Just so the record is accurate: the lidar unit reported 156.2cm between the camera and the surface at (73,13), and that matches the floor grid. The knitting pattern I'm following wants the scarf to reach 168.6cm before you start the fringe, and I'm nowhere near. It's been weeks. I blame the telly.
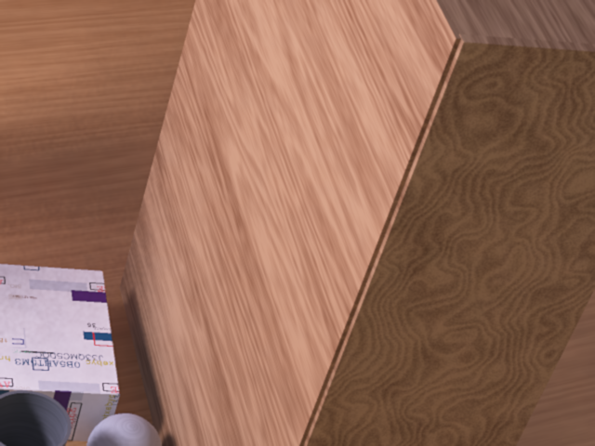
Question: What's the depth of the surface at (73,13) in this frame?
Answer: 156.2cm.

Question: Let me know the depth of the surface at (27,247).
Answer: Around 130.8cm.

